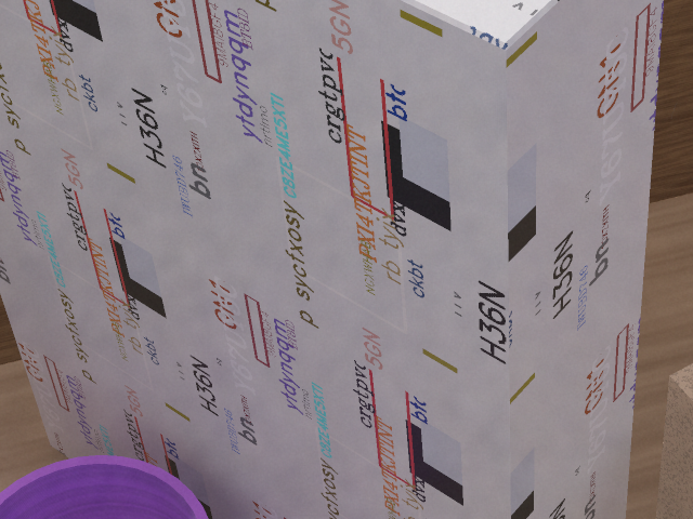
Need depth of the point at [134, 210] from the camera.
46.6 cm.
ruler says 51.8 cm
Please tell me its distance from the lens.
51.8 cm.
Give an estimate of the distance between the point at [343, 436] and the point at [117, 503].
11.5 cm.
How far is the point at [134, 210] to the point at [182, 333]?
5 cm.
